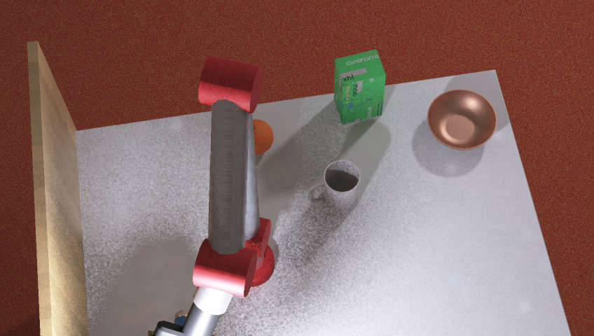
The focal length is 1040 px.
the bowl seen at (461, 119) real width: 0.15 m.
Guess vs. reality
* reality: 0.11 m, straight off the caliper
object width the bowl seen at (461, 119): 0.11 m.
